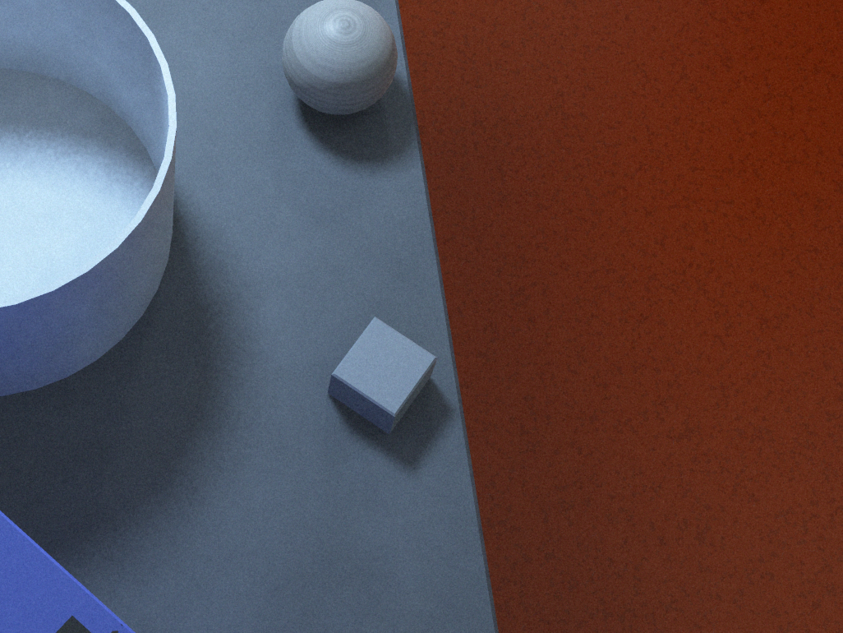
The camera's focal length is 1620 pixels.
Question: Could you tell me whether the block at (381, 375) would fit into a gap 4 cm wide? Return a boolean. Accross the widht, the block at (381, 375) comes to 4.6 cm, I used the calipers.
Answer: false

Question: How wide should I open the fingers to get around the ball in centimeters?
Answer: 7 cm

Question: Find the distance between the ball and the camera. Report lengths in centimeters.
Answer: 97.1 cm

